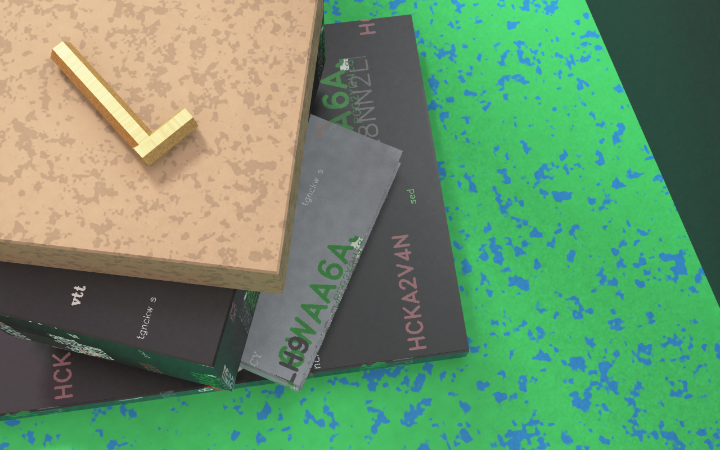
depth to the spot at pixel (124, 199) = 35.3 centimeters
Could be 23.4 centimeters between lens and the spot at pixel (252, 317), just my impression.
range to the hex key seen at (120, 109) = 35.4 centimeters
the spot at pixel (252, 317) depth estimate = 44 centimeters
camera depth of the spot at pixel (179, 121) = 35.4 centimeters
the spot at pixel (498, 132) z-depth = 50.5 centimeters
